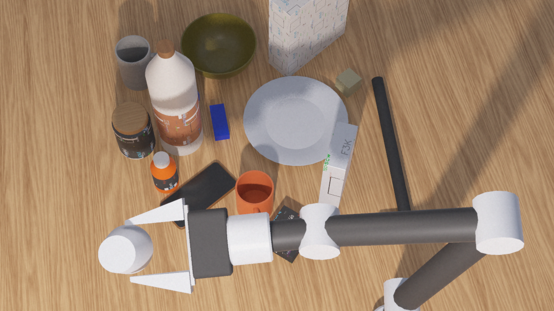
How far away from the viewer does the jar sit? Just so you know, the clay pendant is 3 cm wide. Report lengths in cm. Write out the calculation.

Actual size ~ 7.1 cm
Opposite edges: (115, 136), (151, 124)
Apparent size = sqrt((151 - 115)**2 + (136 - 124)**2) = 38 px
Focal length ~ 800 px
Depth = focal length * actual size / apparent size = 800 * 7.1 / 38 = 149.5 cm
